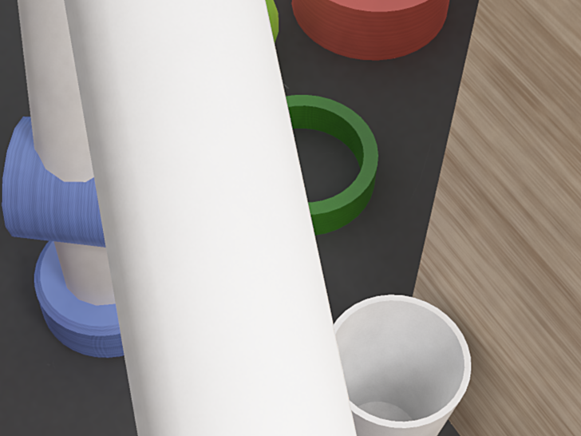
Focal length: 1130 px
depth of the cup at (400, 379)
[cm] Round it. roughly 62cm
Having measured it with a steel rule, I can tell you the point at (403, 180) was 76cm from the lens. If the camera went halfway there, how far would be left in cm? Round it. 38cm
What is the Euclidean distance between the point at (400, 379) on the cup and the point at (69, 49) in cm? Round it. roughly 27cm
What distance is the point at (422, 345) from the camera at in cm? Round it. roughly 61cm
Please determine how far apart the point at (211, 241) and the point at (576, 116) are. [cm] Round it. roughly 21cm
